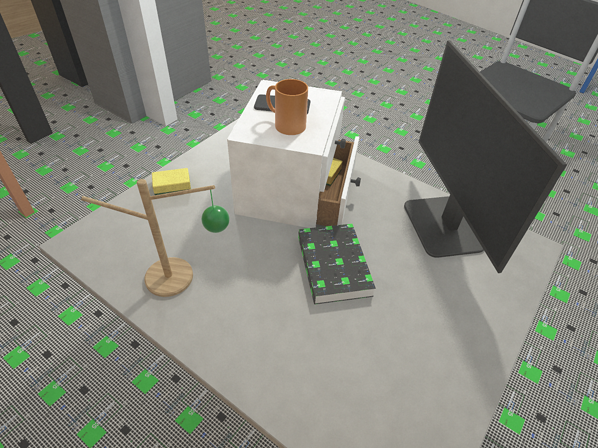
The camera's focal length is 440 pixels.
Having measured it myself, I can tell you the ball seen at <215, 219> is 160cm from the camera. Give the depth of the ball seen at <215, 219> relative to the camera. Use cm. 160
